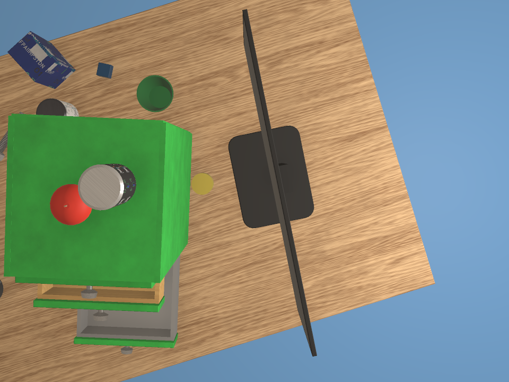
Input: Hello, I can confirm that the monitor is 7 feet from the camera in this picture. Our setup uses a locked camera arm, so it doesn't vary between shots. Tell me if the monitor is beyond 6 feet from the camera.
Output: Yes.
